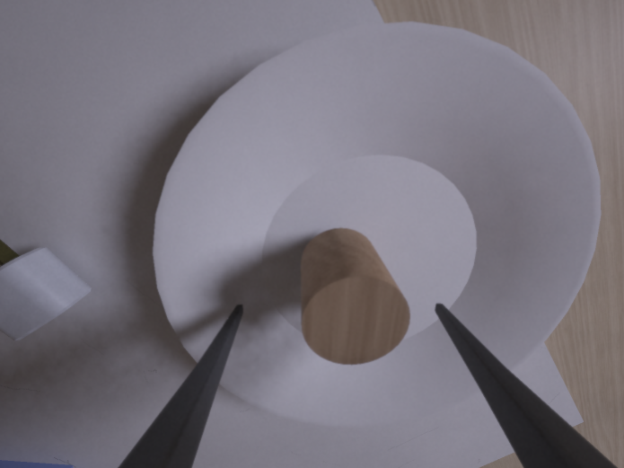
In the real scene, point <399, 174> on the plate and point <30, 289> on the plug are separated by 15 centimetres, point to point.
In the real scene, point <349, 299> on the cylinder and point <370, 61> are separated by 7 centimetres, point to point.
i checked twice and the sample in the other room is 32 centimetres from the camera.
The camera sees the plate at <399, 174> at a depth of 10 centimetres.
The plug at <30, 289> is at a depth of 10 centimetres.
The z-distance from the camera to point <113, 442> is 16 centimetres.
